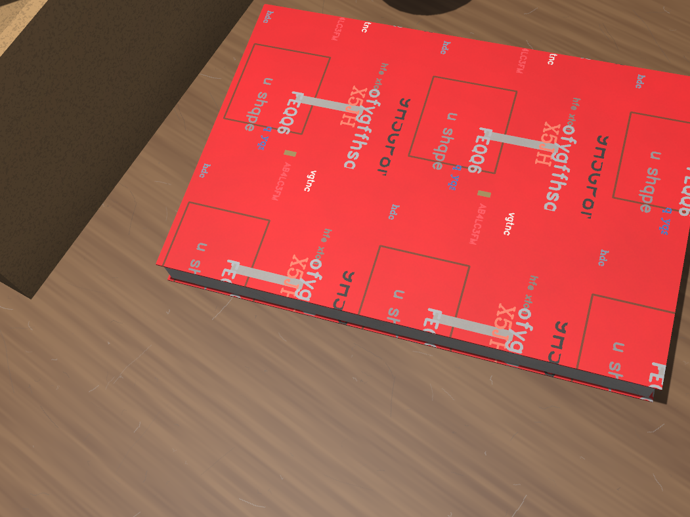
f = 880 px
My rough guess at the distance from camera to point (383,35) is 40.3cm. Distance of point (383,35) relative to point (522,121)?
8.8cm
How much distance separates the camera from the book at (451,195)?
41.8cm
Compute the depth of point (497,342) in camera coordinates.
38.6cm
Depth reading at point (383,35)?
46.2cm
